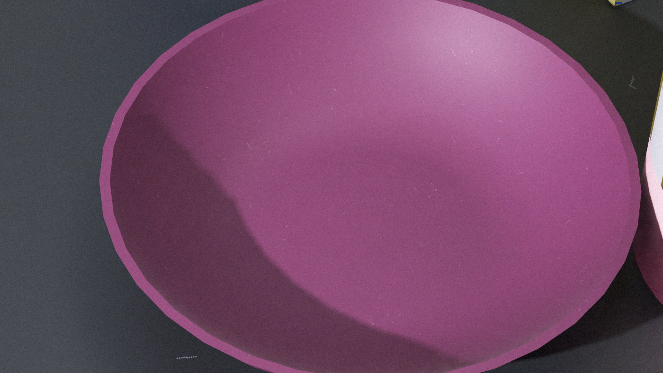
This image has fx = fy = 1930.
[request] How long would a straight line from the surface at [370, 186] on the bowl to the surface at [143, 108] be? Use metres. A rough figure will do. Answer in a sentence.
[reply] Taking depth into account, the surface at [370, 186] on the bowl and the surface at [143, 108] are 0.07 m apart.
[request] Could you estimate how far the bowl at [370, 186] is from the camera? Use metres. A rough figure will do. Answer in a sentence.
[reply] Relative to the camera, the bowl at [370, 186] sits at a depth of 0.59 m.
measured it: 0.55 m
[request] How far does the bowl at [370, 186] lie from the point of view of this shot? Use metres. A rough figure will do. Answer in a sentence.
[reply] The camera is separated from the bowl at [370, 186] by 0.55 m.
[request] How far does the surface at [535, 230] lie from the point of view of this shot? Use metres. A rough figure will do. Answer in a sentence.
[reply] Seen from the camera, the surface at [535, 230] lies at a depth of 0.54 m.
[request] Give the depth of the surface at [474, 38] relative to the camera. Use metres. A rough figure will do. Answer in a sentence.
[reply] The depth of the surface at [474, 38] is 0.56 m.
